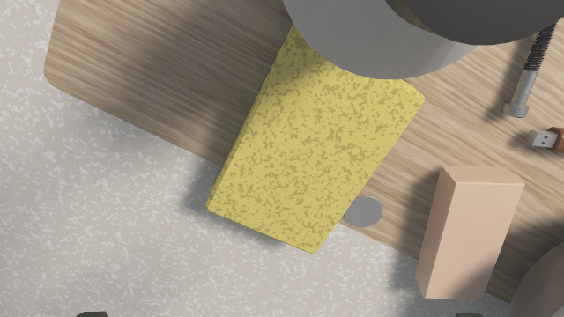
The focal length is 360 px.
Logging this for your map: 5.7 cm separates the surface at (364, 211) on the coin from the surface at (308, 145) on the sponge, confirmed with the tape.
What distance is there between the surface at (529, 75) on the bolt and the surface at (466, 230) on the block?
7 cm

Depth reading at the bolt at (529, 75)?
Depth: 14.1 cm.

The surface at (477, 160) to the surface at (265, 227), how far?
10.2 cm

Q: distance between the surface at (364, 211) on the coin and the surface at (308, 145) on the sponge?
It's 5.7 cm.

